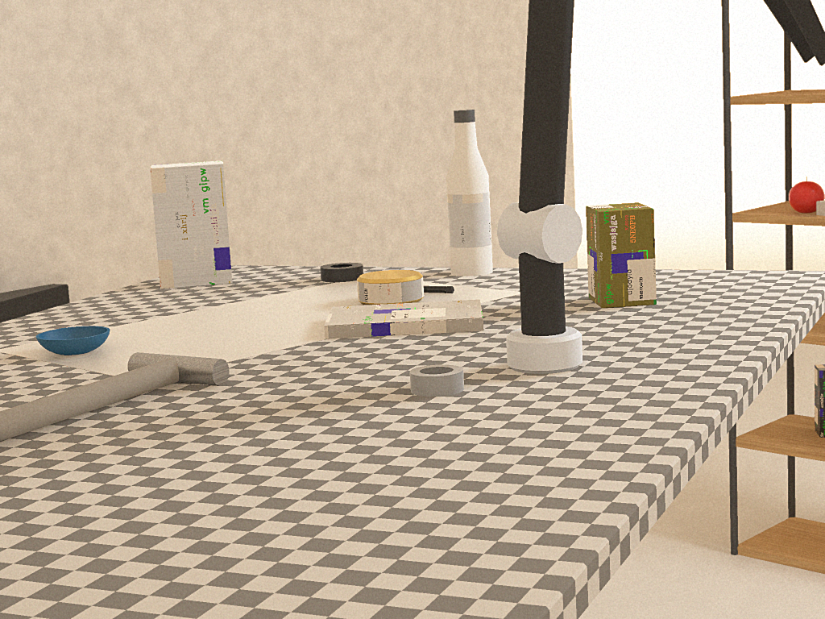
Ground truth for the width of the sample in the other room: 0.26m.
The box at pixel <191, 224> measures 0.1m across.
